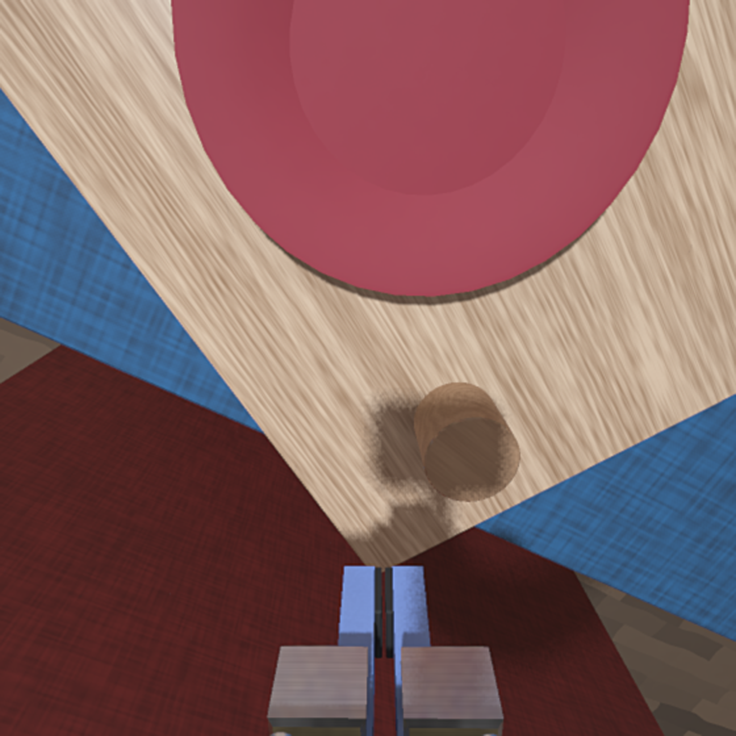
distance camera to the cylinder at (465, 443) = 10 inches
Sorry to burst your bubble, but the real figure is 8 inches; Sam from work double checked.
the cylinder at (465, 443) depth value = 8 inches
